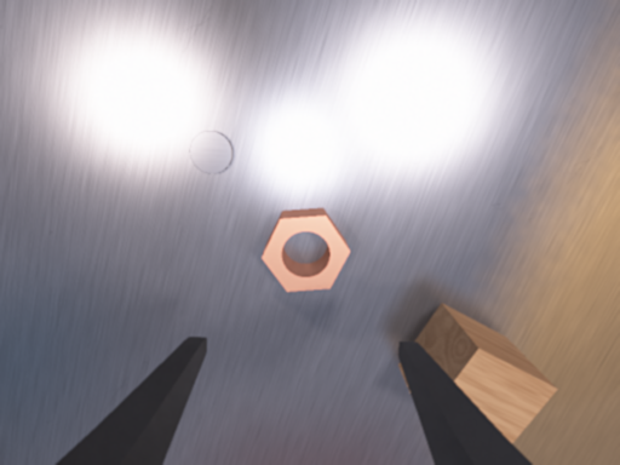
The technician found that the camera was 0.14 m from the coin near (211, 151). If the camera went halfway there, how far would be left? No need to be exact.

0.07 m

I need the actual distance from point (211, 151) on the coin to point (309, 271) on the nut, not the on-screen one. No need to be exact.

0.06 m

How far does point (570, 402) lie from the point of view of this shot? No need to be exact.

0.18 m

